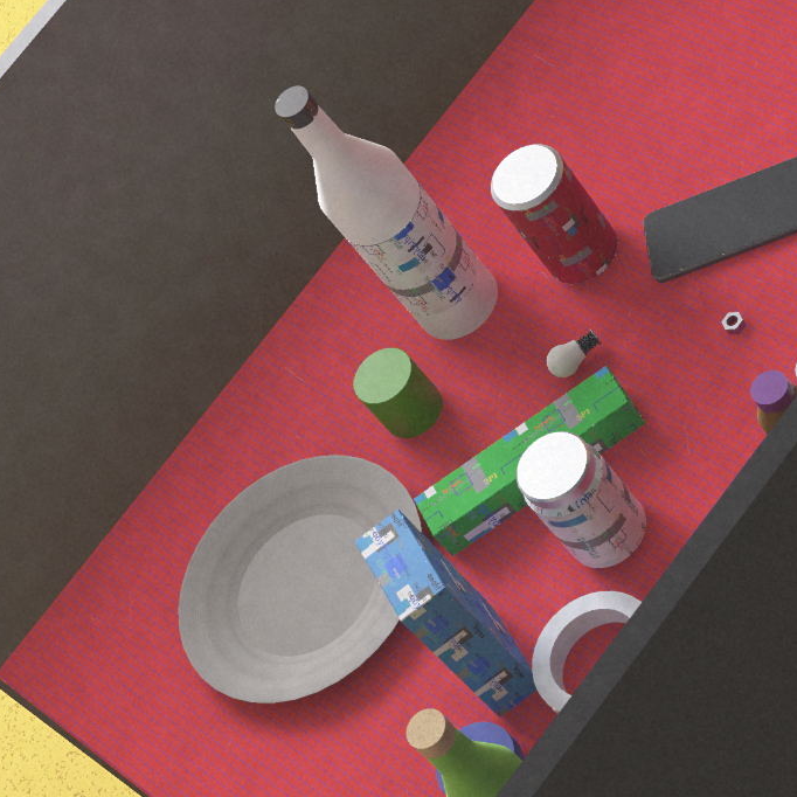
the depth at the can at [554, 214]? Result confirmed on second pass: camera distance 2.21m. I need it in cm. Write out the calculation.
Depth ≈ 221.0 cm (your figure)
There's nothing to calculate: the depth is 221.0 cm.
